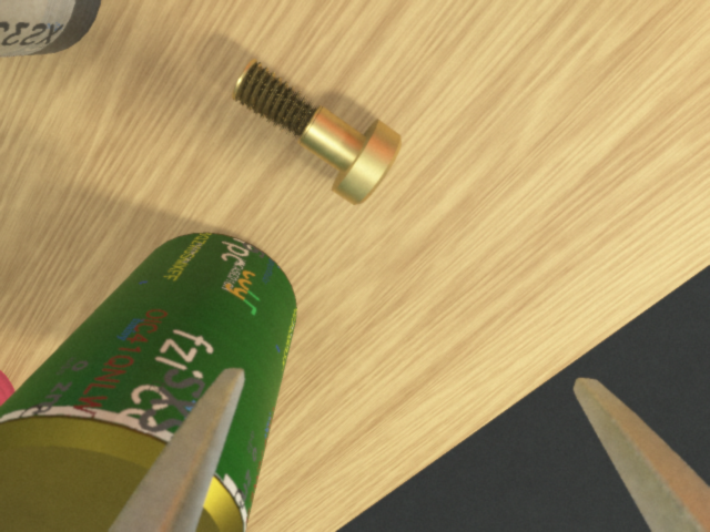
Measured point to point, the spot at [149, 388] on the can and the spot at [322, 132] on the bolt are 9.4 cm apart.
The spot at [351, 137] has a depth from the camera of 14.9 cm.
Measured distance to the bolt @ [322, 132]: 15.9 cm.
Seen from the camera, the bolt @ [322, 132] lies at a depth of 15.9 cm.
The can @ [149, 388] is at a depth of 11.6 cm.
